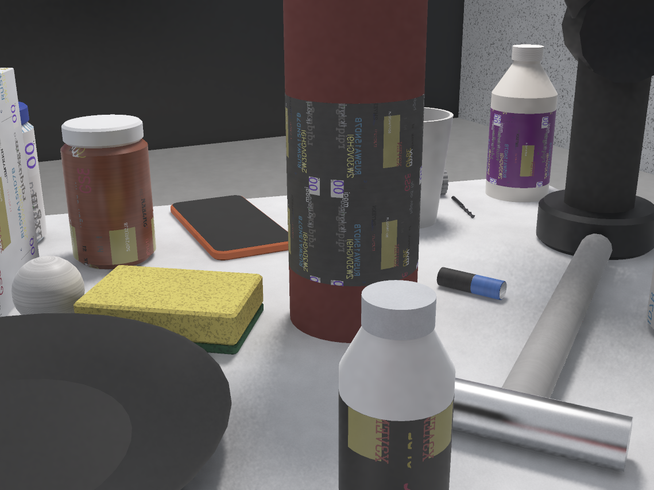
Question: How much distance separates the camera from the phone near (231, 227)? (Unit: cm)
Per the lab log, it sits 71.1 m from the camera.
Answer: That 71.1 m doesn't fit this picture. I'd estimate 71.1 centimeters.

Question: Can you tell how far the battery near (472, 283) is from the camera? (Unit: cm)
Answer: Maybe 58.3 centimeters.

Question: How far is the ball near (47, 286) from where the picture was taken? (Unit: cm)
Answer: It's roughly 51.6 centimeters from the lens.

